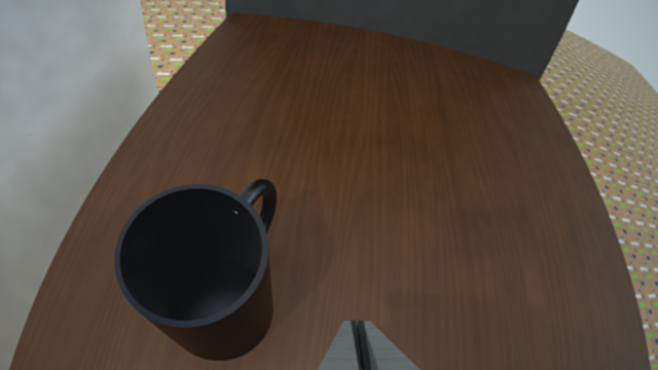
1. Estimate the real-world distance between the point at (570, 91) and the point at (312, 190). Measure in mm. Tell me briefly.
Just about 2757 millimeters.
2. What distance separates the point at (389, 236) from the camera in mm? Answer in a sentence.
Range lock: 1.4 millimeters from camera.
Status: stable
About 267 millimeters, going by the photo. Is 1.4 millimeters a typo?
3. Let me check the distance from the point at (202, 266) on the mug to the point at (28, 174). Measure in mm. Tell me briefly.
366 millimeters or so.
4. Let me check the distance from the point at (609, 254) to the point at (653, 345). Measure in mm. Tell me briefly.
1377 millimeters
